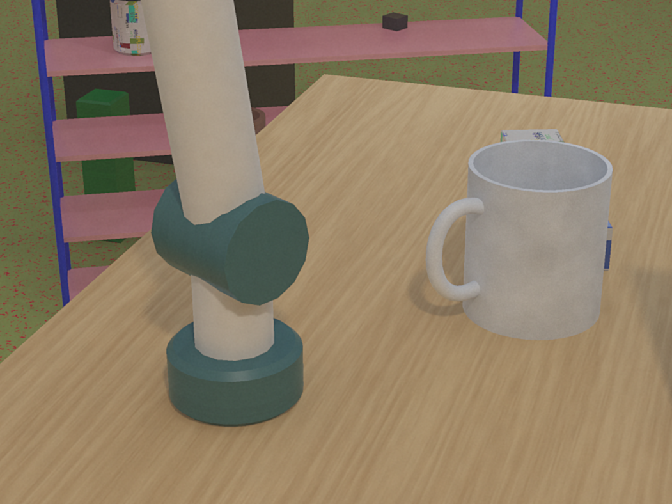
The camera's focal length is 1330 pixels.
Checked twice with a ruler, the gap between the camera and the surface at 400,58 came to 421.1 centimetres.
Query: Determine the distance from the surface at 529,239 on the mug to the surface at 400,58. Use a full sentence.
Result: A string stretched from the surface at 529,239 on the mug to the surface at 400,58 would measure 332.4 centimetres.
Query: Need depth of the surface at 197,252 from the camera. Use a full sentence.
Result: The surface at 197,252 is at a depth of 83.1 centimetres.
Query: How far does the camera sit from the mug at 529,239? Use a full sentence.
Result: Along the camera's viewing axis, the mug at 529,239 is 94.4 centimetres out.
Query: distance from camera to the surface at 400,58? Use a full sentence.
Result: The surface at 400,58 is at a depth of 421.1 centimetres.
